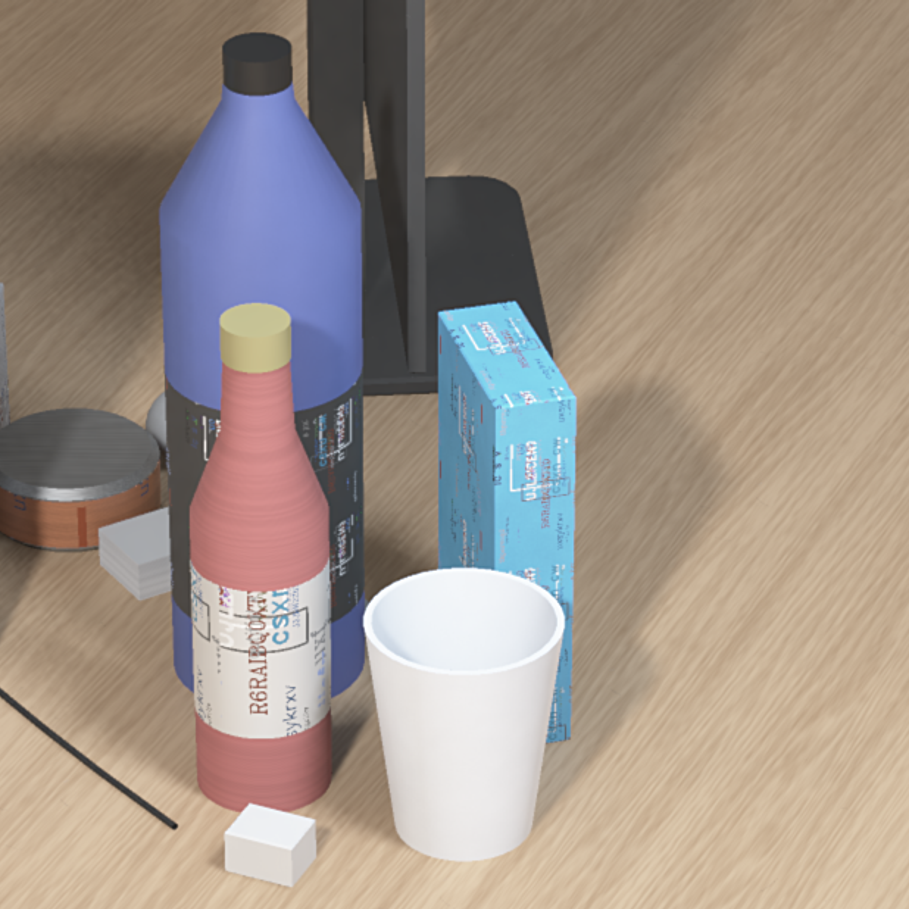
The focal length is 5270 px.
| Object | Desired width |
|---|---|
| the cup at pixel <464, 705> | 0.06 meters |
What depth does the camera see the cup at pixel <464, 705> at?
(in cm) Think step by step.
Physical span ≈ 7.5 cm
Edges: (375, 700), (548, 727)
Span in pixels = √((548 - 375)² + (727 - 700)²) = 175 px
Depth = focal length × physical span / span in pixels = 5270 × 7.5 / 175 = 225.9 cm
